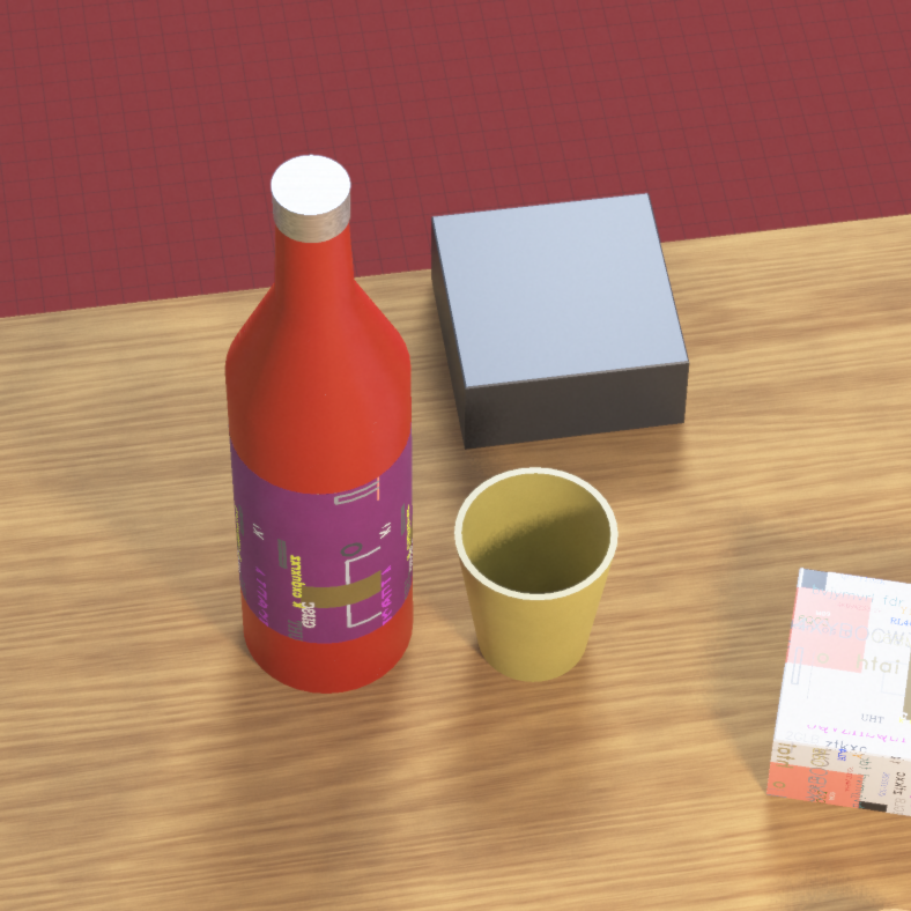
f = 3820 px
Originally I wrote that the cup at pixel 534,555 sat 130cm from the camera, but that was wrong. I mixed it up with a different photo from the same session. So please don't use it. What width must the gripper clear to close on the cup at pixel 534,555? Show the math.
Distance from the camera ≈ 166.0 cm
Opposite edges: (456, 550), (601, 594)
Size in the image = √((601 - 456)² + (594 - 550)²) = 152 px
Actual size = distance from the camera × size in the image / focal length = 166.0 × 152 / 3820 = 6.6 cm
